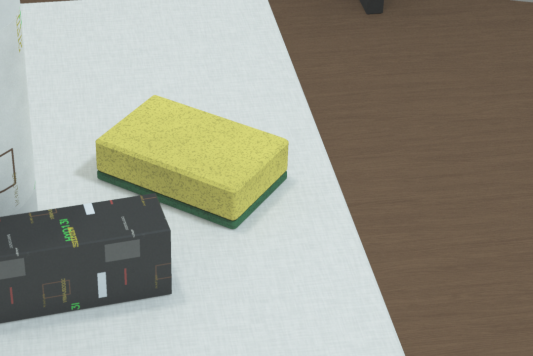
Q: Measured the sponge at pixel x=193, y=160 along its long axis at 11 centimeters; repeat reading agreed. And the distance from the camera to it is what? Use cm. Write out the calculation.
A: Actual size ~ 11.0 cm (given)
Endpoints: (105, 132), (275, 189)
Size in pixels = sqrt((275 - 105)**2 + (189 - 132)**2) = 179 px
Focal length ~ 1320 px
Distance from the camera = focal length * actual size / size in pixels = 1320 * 11.0 / 179 = 81.1 cm
